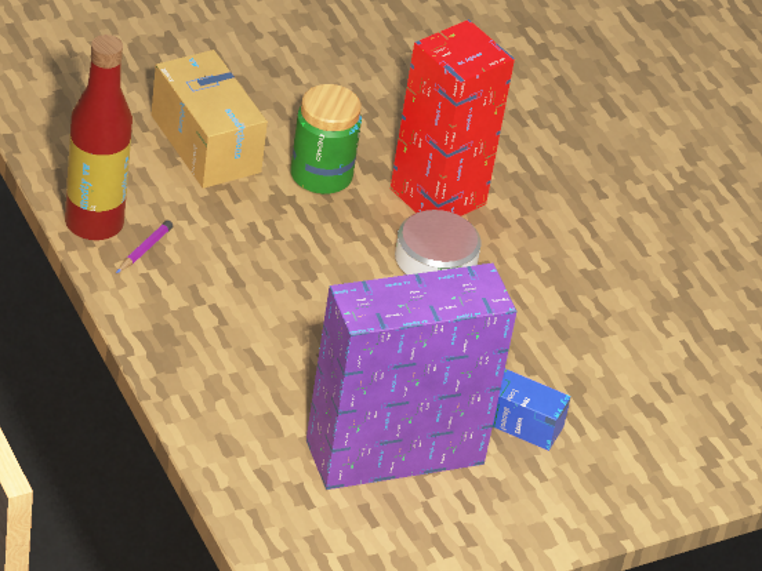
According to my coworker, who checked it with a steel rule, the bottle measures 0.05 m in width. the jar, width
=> roughly 0.05 m
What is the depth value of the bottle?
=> roughly 2.48 m
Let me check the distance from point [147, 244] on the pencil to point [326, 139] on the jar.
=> roughly 0.18 m
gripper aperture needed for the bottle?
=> 0.05 m
